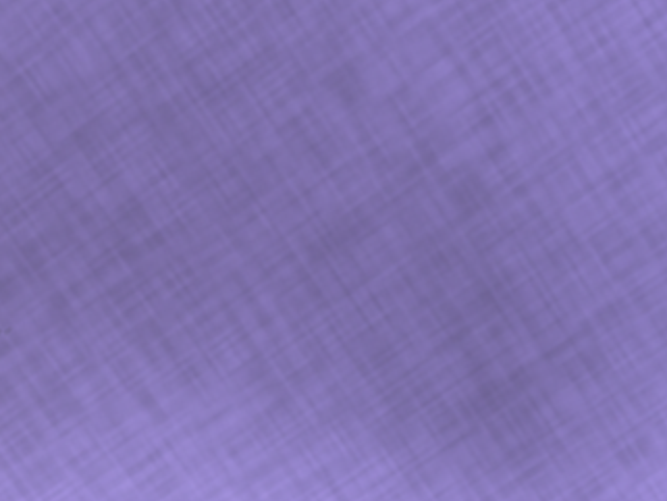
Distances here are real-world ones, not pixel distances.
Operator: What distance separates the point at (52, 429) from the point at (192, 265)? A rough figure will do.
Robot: 4 centimetres.
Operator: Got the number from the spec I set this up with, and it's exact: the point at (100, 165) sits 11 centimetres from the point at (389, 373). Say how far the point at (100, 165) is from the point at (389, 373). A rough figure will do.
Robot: 11 centimetres.
